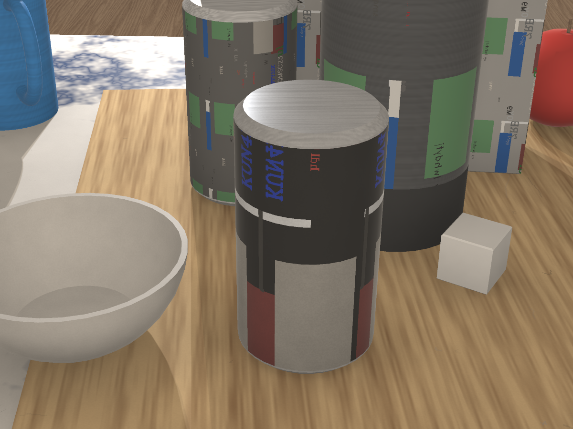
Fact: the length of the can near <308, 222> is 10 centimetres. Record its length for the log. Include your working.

Actual size = 10.0 cm (as stated)
Answer: 10.0 cm
